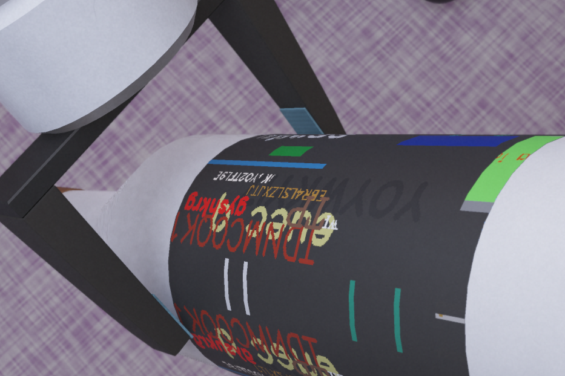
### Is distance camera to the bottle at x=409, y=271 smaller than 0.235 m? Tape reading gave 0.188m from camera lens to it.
Yes.

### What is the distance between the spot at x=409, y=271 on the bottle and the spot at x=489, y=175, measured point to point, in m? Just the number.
0.024

